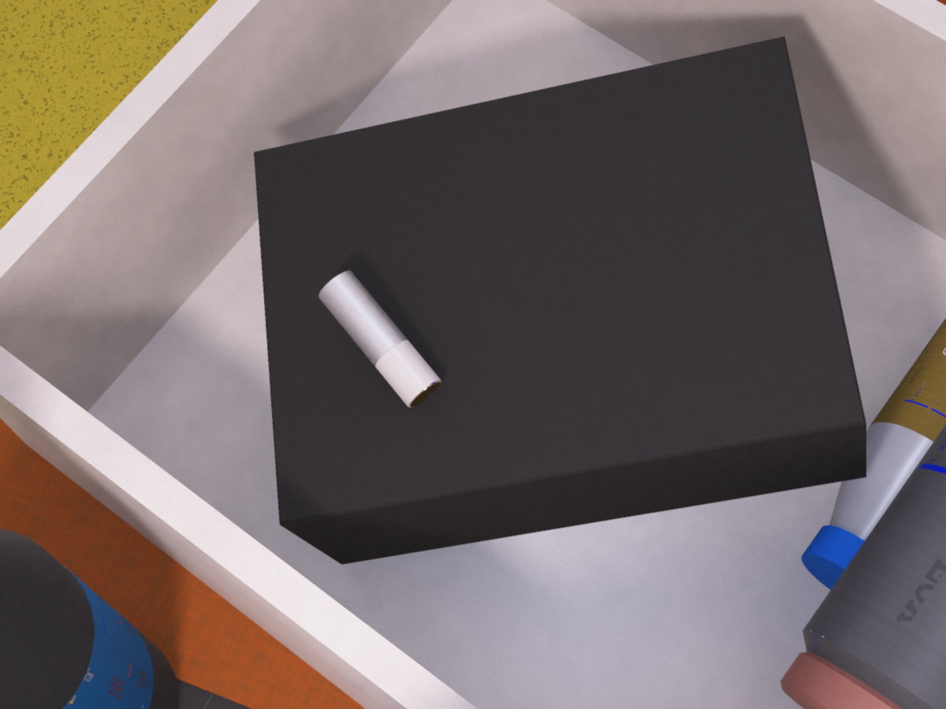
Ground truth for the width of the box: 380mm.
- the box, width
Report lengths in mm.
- Based on your figure, 380mm.
